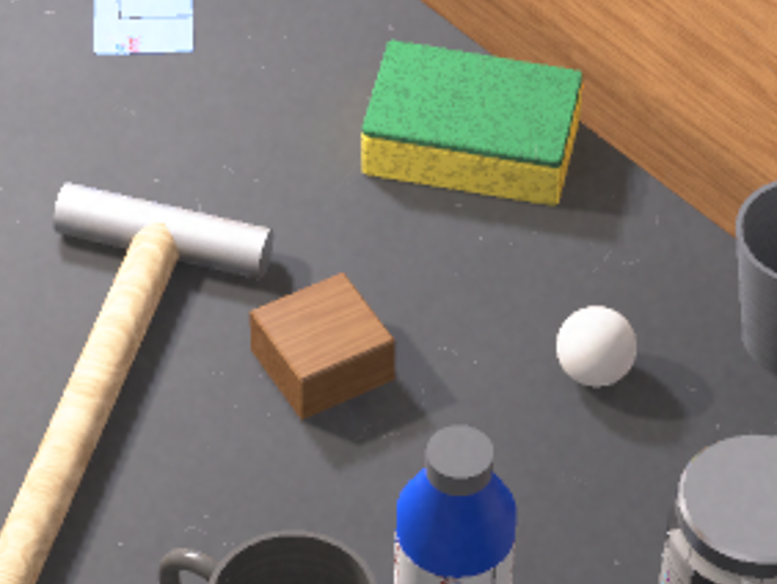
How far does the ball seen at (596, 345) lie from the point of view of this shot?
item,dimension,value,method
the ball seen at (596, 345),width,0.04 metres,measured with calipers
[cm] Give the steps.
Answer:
Physical span = 4.0 cm (as stated)
Opposite edges: (569, 373), (624, 319)
Span in pixels = sqrt((624 - 569)**2 + (373 - 319)**2) = 77 px
Focal length ~ 3650 px
Depth = focal length * physical span / span in pixels = 3650 * 4.0 / 77 = 189.6 cm
